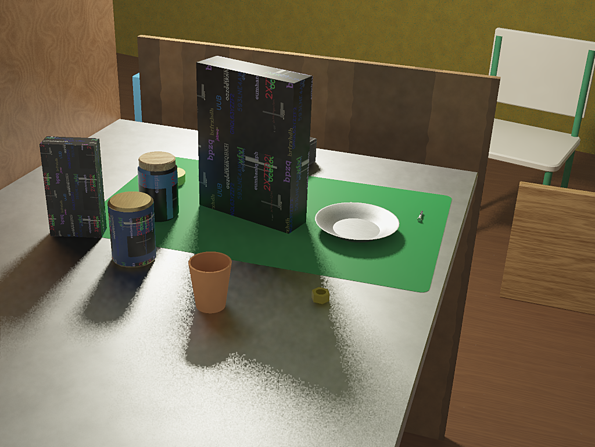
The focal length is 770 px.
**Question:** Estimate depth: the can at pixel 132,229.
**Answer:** I'd estimate 125.3 cm.

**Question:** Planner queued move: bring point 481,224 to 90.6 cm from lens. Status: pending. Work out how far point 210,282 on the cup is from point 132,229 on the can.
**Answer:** I get 19.3 cm.

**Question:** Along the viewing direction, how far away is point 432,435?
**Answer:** 223 cm.

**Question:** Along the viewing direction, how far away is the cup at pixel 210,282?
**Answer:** Its depth is about 114.3 cm.

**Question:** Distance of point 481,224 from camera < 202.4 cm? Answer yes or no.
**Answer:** No.

